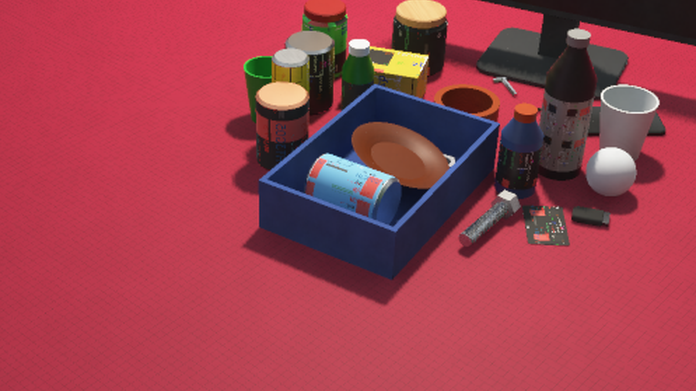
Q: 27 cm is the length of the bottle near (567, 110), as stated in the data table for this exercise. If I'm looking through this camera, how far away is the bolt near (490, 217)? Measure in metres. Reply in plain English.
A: That's 1.86 m.
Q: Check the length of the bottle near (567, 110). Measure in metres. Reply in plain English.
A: 0.27 m, as you mentioned.
